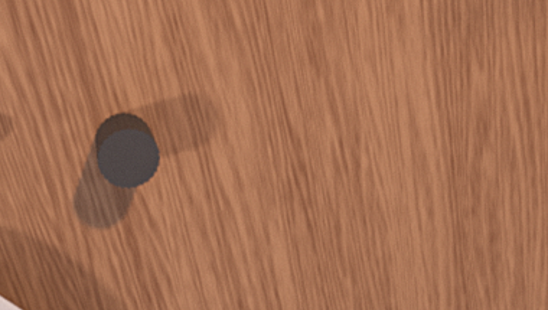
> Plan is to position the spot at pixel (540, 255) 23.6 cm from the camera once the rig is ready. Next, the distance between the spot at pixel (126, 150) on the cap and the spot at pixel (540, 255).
roughly 23.7 cm
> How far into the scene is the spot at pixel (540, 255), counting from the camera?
I'd estimate 36.2 cm.
